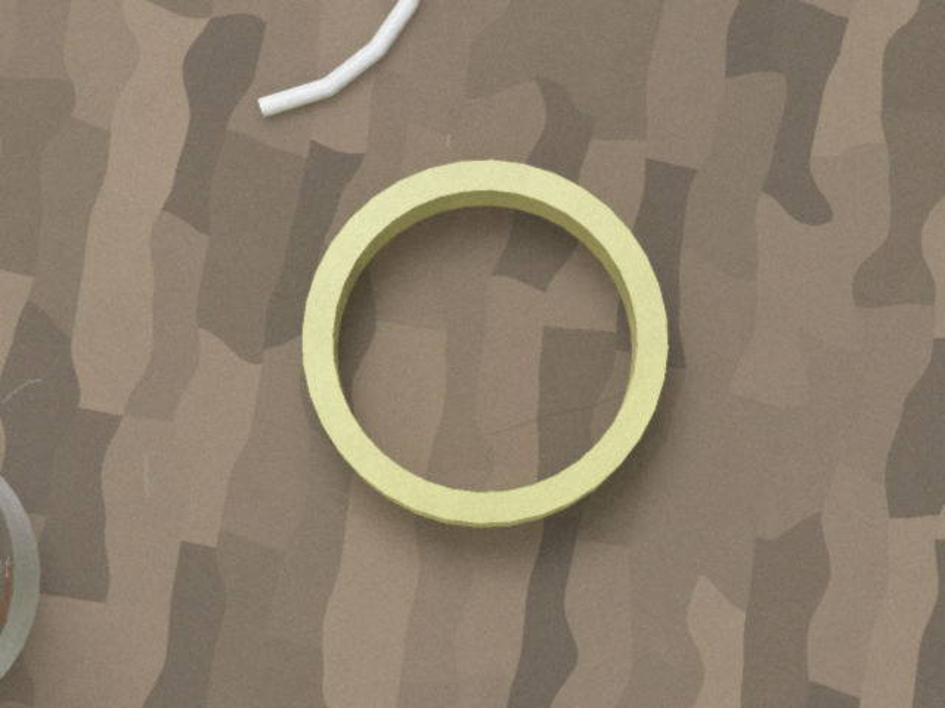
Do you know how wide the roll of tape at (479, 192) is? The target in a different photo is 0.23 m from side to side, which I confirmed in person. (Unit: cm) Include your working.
Depth ≈ 68.4 cm
Endpoints: (356, 213), (614, 471)
Apparent size = √((614 - 356)² + (471 - 213)²) = 365 px
Focal length ≈ 2750 px
Physical size = depth · apparent size / focal length = 68.4 · 365 / 2750 = 9.1 cm
